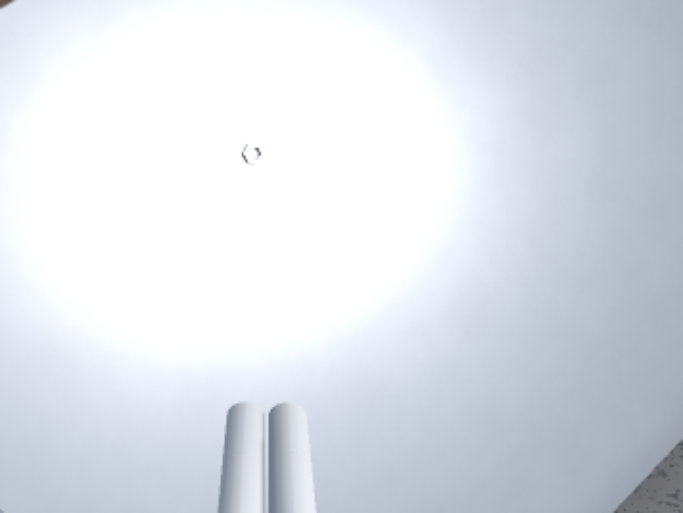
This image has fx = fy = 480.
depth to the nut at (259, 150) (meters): 0.38
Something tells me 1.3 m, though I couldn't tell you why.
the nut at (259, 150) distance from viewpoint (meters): 0.38
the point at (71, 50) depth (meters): 0.31
